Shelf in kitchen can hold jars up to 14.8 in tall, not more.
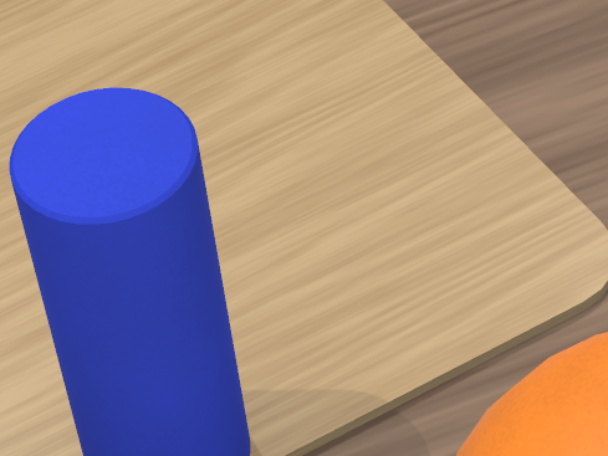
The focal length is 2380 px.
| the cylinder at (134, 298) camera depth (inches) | 14.2 |
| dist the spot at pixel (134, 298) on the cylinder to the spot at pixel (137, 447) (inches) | 1.5 |
